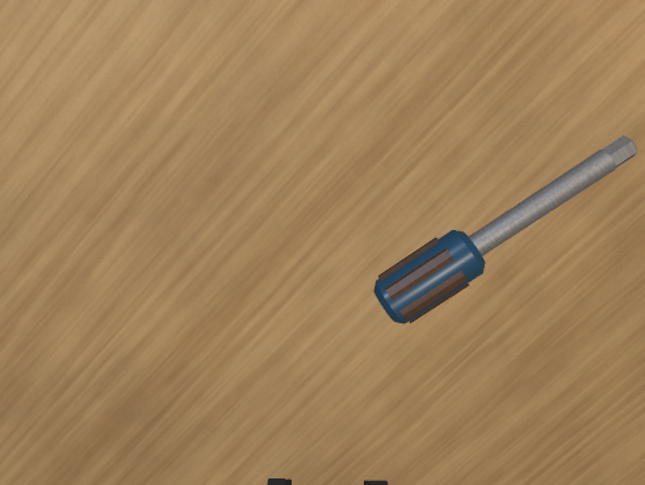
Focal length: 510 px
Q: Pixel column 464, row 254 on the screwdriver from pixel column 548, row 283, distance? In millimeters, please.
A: A straight line from pixel column 464, row 254 on the screwdriver to pixel column 548, row 283 would be 53 millimeters long.
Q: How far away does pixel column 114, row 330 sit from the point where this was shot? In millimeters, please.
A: The z-distance from the camera to pixel column 114, row 330 is 227 millimeters.
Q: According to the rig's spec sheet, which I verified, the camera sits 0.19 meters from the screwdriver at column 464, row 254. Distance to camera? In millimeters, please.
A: Relative to the camera, the screwdriver at column 464, row 254 sits at a depth of 190 millimeters.
